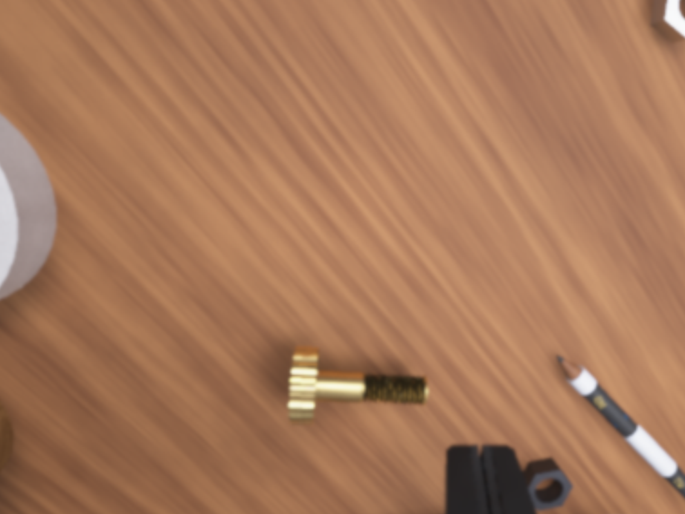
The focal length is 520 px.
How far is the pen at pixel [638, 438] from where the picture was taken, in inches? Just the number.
6.8
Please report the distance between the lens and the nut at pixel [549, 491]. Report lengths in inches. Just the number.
7.2
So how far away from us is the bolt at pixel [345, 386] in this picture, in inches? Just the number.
6.3
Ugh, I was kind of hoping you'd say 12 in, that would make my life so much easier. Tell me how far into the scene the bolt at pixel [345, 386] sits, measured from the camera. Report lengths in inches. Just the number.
6.3
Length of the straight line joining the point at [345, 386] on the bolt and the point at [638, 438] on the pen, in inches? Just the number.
4.4
